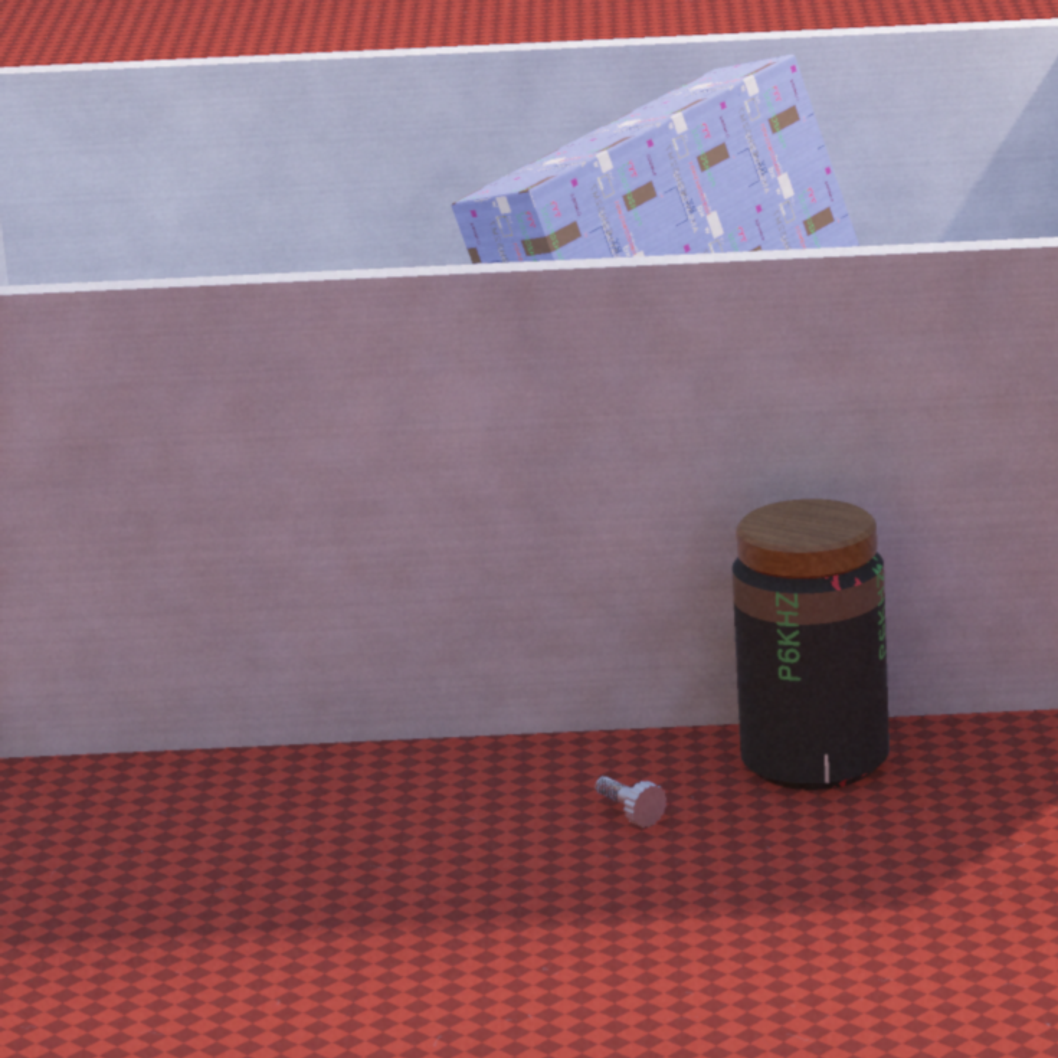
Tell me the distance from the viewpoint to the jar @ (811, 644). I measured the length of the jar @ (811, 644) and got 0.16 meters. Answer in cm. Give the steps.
Actual span = 16.0 cm (as stated)
Endpoints: (804, 500), (817, 789)
Span in the image = sqrt((817 - 804)**2 + (789 - 500)**2) = 289 px
Focal length ~ 3940 px
Depth = focal length * actual span / span in the image = 3940 * 16.0 / 289 = 218.1 cm
